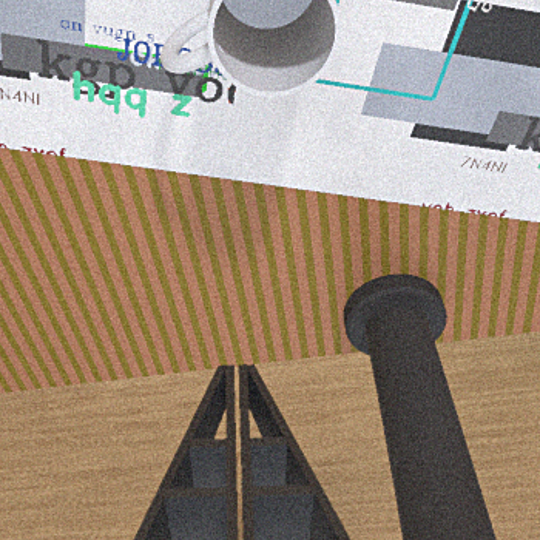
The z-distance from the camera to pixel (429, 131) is 49.1 cm.
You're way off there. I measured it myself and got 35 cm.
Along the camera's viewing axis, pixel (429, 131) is 35 cm out.
